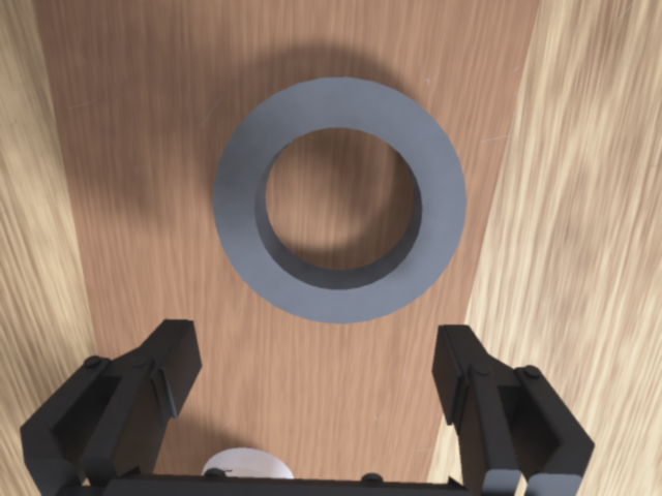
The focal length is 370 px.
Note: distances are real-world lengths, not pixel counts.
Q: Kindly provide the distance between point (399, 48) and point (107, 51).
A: Just about 134 mm.
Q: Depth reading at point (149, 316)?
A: About 222 mm.
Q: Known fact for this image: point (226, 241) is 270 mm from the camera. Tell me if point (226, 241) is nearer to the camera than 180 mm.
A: no
